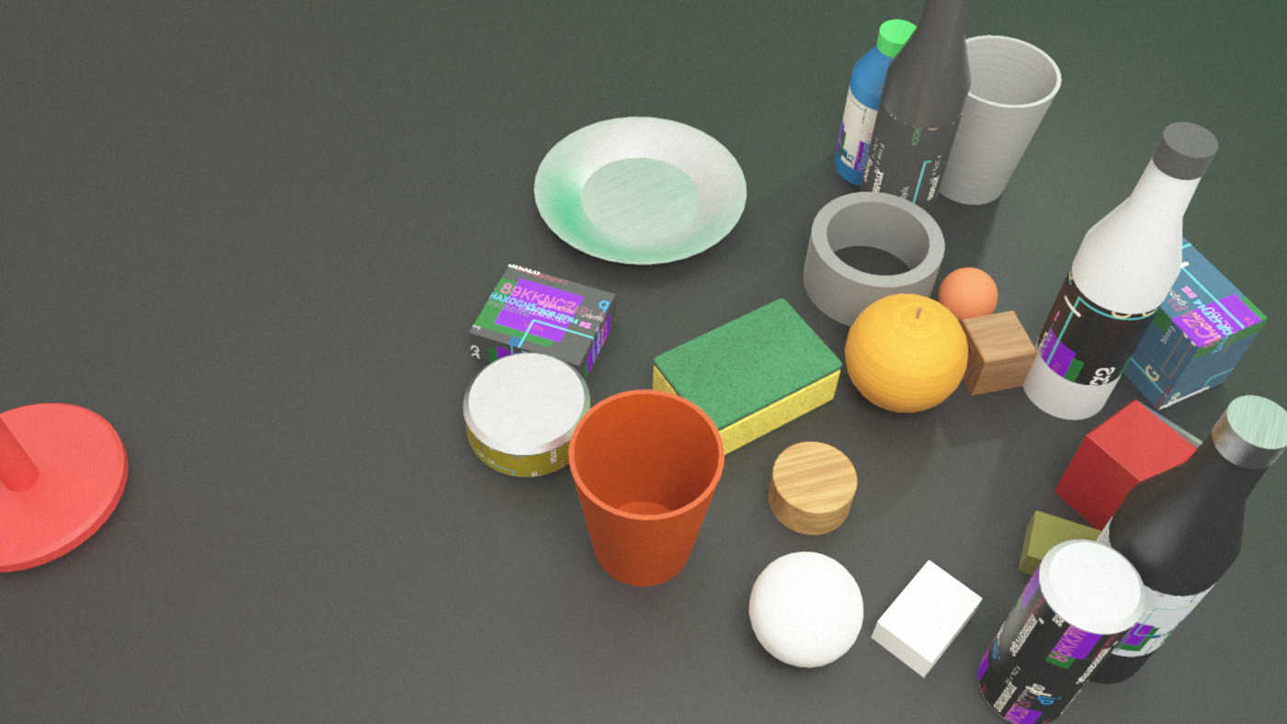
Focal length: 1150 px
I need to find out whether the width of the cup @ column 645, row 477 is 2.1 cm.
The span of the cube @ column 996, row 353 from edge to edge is 4.5 cm.
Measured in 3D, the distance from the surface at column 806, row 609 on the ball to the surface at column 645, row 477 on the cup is 14.5 cm.
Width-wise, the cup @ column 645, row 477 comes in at 8.6 cm.
